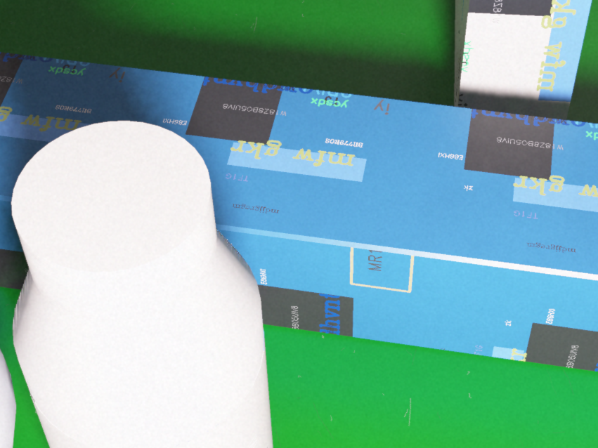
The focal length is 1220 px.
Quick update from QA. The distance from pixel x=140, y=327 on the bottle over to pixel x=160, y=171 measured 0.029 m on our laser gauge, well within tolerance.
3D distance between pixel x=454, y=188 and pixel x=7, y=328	0.135 m
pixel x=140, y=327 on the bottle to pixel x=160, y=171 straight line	0.029 m
